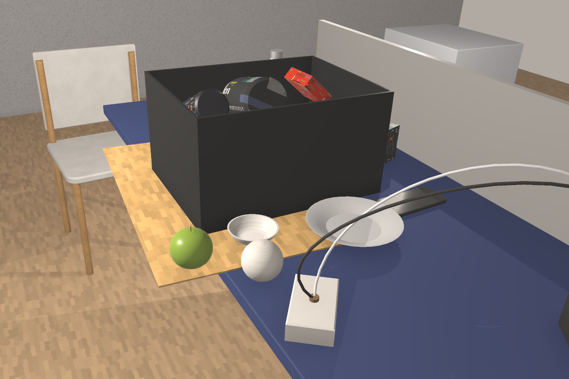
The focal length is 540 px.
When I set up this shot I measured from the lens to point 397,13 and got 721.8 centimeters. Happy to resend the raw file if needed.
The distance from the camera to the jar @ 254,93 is 127.6 centimeters.
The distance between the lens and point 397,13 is 721.8 centimeters.
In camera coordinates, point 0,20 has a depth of 474 centimeters.
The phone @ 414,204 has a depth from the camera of 143 centimeters.
